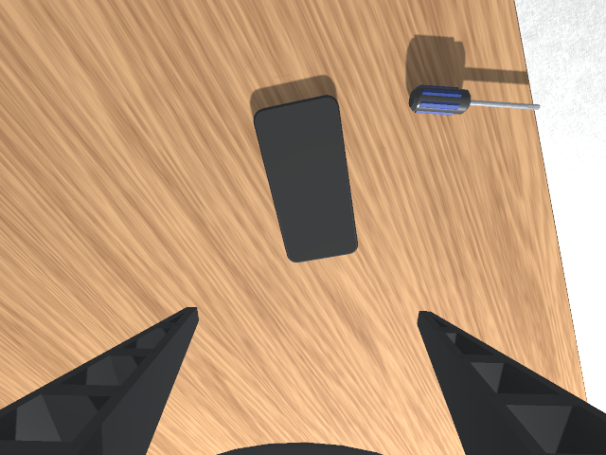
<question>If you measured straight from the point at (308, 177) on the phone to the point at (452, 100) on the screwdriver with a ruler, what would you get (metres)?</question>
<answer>0.132m</answer>
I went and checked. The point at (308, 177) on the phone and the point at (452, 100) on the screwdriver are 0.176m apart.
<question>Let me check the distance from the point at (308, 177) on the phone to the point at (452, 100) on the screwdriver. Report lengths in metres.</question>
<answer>0.176m</answer>
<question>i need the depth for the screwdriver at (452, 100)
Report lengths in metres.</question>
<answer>0.32m</answer>
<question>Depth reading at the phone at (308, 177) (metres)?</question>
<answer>0.372m</answer>
